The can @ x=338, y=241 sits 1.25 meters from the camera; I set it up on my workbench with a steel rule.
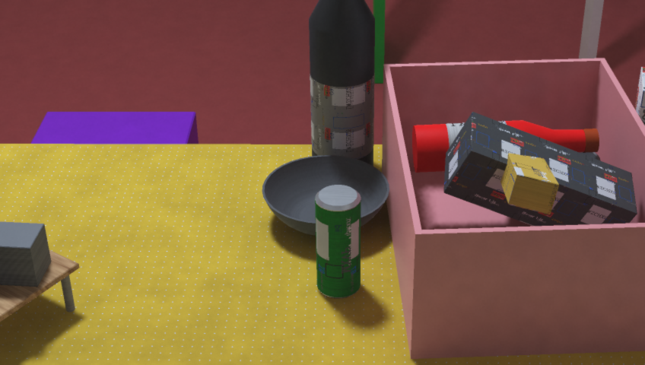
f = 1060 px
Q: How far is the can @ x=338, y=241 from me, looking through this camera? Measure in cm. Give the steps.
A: Depth = 125.0 cm (your figure)
No estimate is needed, so the answer is 125.0 cm.
